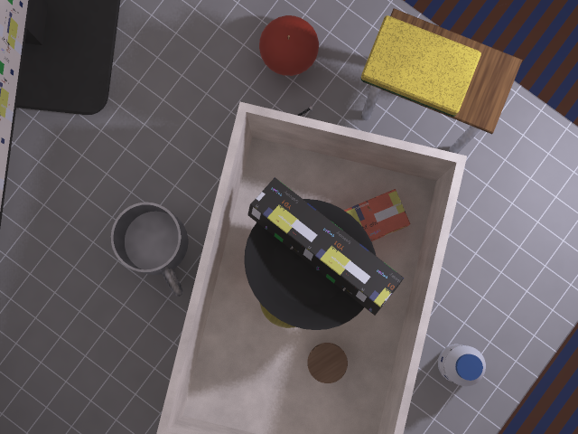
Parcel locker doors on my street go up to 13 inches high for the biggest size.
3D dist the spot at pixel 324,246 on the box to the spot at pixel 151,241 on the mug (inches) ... 10.4
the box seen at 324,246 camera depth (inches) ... 45.6
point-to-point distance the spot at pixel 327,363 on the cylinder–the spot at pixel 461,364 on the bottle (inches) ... 6.7
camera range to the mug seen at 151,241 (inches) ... 51.8
